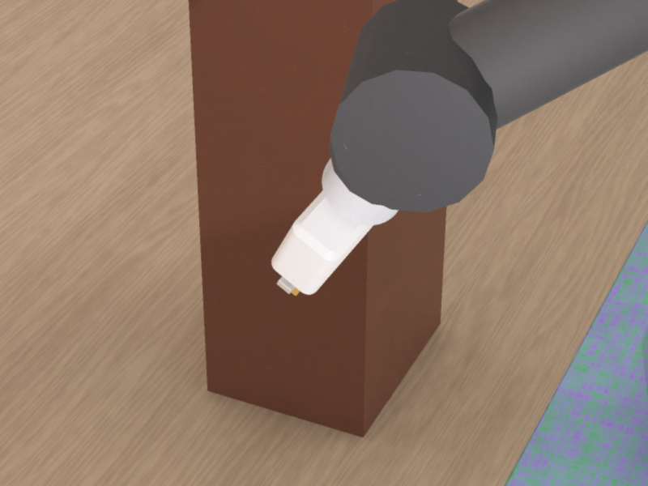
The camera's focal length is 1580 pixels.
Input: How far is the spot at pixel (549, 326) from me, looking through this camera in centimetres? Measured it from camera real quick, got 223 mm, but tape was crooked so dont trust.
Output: Approximately 253.1 cm.
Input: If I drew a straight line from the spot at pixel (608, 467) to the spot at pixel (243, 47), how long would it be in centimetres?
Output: Approximately 101.4 cm.
